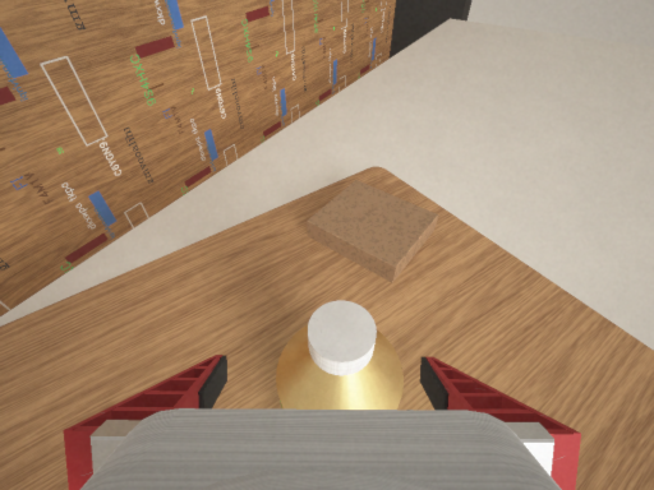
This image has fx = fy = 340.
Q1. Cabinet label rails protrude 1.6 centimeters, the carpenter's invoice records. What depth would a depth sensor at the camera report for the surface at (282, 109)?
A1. 85.2 centimeters

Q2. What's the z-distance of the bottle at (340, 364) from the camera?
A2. 13.9 centimeters

